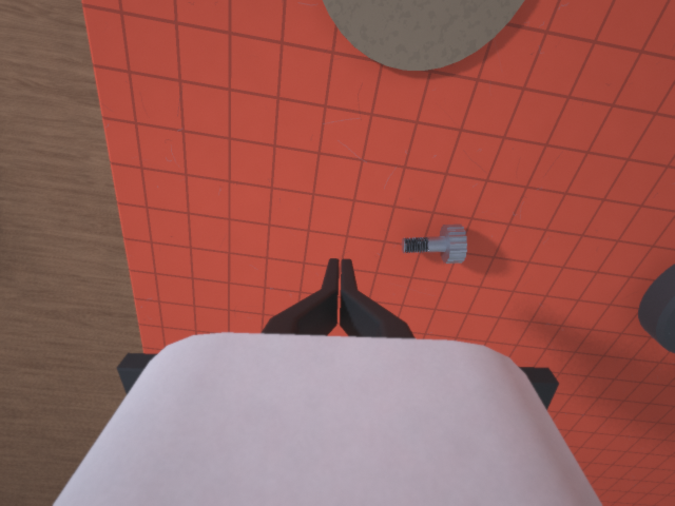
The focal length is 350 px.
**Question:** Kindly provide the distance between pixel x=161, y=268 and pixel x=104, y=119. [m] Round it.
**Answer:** roughly 0.1 m

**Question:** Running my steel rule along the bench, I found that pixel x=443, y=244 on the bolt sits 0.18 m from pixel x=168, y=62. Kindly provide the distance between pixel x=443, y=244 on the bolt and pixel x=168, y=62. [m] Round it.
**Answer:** 0.18 m

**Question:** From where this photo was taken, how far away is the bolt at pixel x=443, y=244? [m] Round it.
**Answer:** roughly 0.21 m

